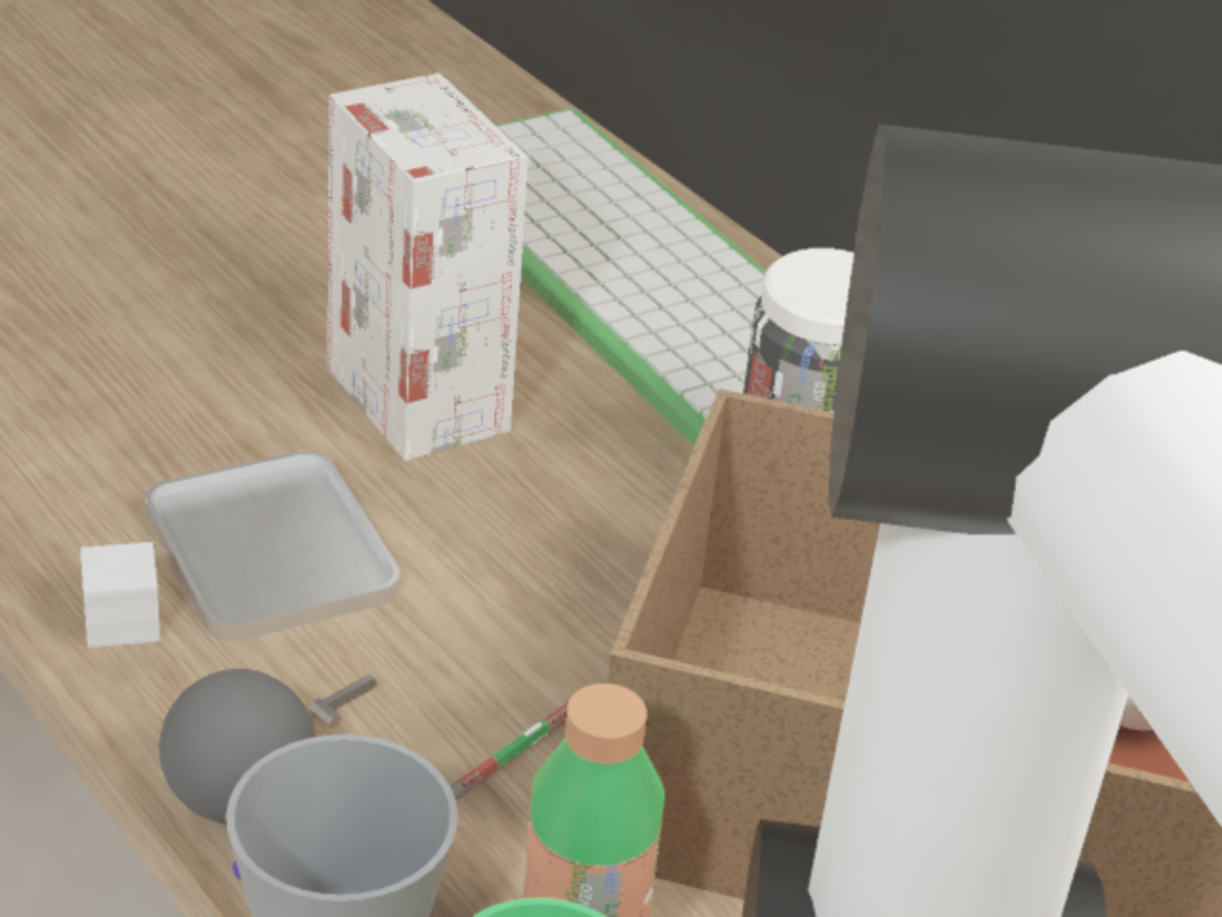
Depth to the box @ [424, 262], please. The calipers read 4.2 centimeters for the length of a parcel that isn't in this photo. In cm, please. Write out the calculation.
Real span ≈ 19.8 cm
Endpoints: (428, 75), (428, 453)
Span in pixels = 453 - 75 = 378 px
Focal length ≈ 2300 px
Distance = focal length * real span / span in pixels = 2300 * 19.8 / 378 = 120.5 cm
